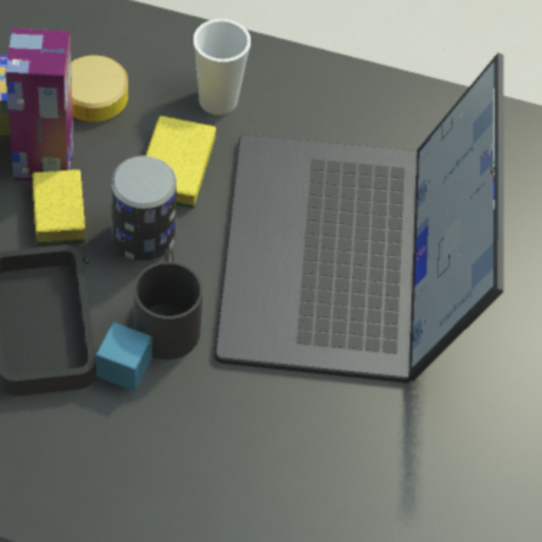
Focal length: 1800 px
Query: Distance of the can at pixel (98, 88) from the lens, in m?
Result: 2.2 m
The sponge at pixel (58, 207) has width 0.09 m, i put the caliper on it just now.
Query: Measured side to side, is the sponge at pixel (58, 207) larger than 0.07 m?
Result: yes
